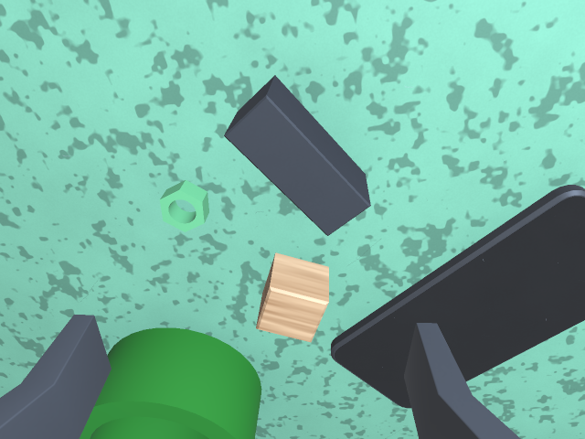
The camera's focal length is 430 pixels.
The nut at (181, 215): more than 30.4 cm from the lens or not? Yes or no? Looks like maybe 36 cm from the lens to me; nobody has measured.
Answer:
no
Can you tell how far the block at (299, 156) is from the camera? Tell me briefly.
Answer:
Measured from the camera, the block at (299, 156) is 15.4 cm away.
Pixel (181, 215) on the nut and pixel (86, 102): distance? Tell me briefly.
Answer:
The direct distance between pixel (181, 215) on the nut and pixel (86, 102) works out to 6.2 cm.
